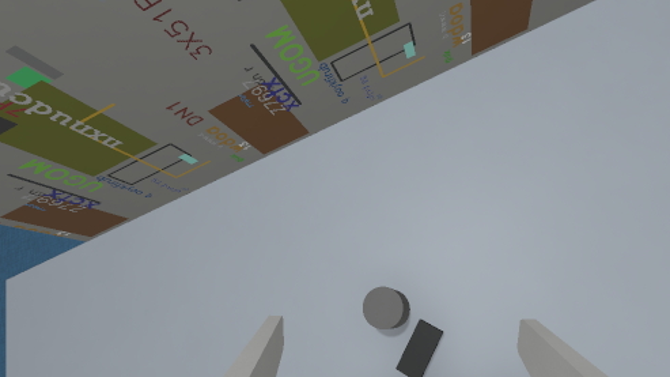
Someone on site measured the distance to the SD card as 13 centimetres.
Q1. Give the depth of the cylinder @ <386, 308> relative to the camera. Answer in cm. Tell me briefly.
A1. 37.3 centimetres.

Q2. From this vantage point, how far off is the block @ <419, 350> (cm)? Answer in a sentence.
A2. The block @ <419, 350> sits about 37.3 centimetres away.

